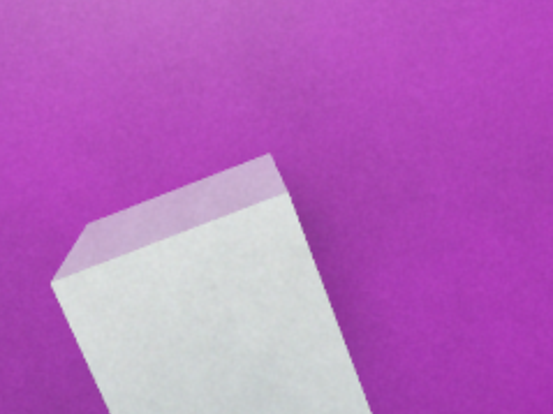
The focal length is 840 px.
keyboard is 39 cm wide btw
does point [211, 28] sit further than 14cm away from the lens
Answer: yes
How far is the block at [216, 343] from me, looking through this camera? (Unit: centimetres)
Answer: ~16.1cm
